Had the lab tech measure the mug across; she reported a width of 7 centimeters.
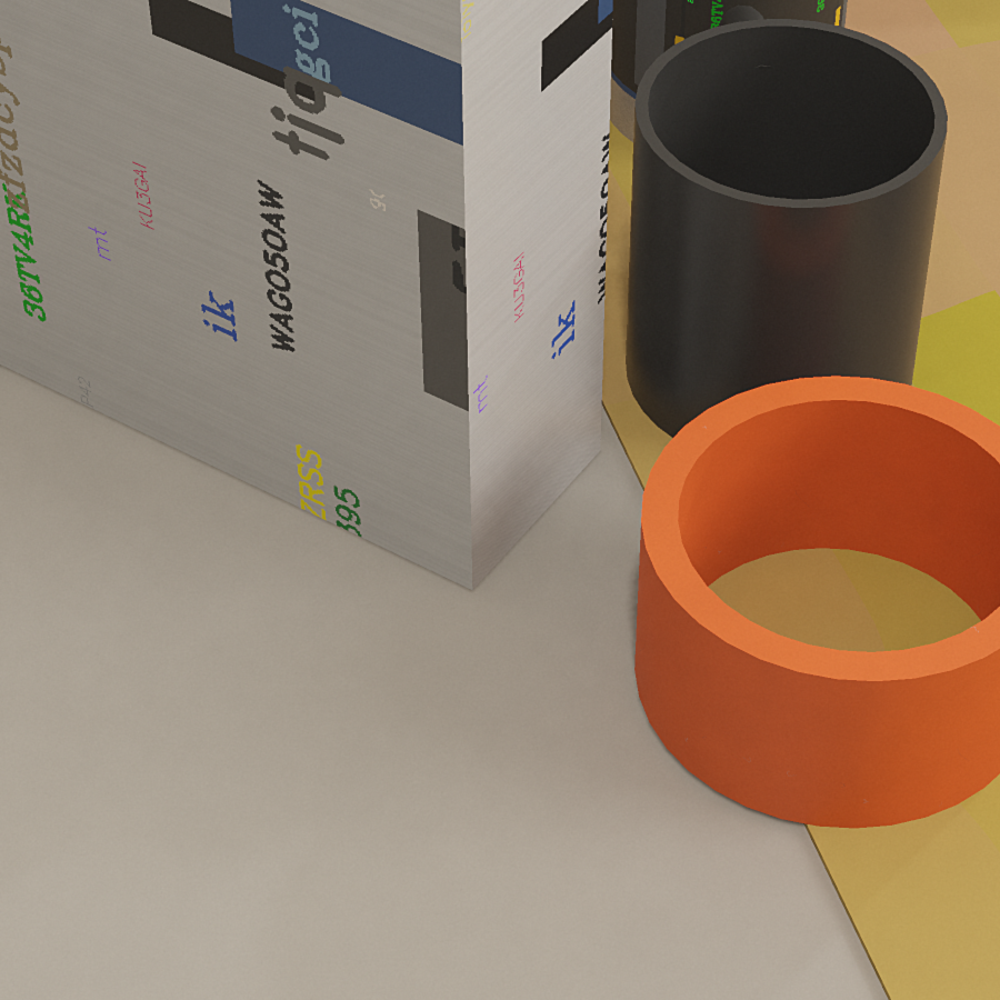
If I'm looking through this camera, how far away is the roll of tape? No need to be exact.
61 centimeters.
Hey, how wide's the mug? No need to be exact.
7 centimeters.
